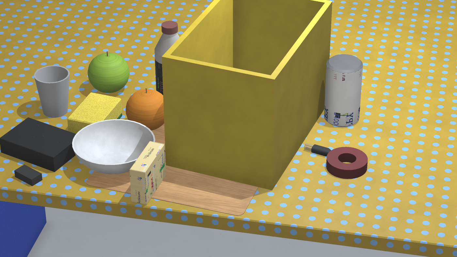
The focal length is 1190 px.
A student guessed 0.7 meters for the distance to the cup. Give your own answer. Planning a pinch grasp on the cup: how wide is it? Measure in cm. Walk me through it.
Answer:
Depth ~ 220.6 cm
Edges: (38, 95), (68, 87)
Size in pixels = sqrt((68 - 38)**2 + (95 - 87)**2) = 31 px
Actual size = depth * size in pixels / focal length = 220.6 * 31 / 1190 = 5.7 cm
